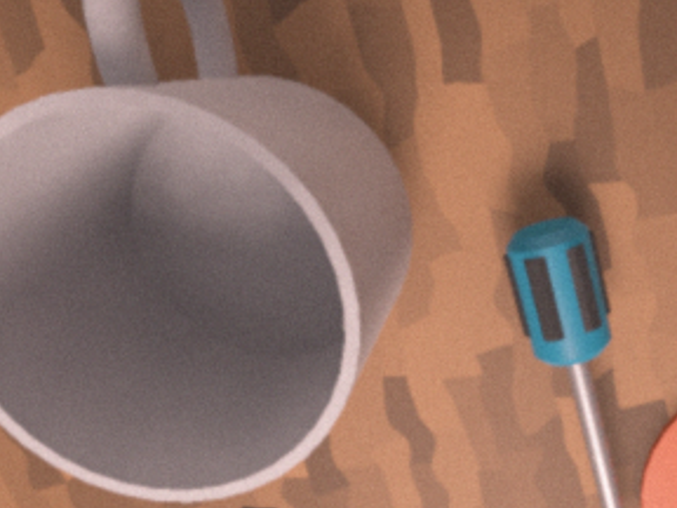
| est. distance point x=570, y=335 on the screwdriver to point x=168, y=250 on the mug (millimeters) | 127 |
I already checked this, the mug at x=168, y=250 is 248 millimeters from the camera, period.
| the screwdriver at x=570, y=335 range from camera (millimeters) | 203 |
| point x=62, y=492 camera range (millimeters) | 287 |
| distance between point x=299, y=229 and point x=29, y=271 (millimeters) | 74 |
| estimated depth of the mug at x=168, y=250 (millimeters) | 248 |
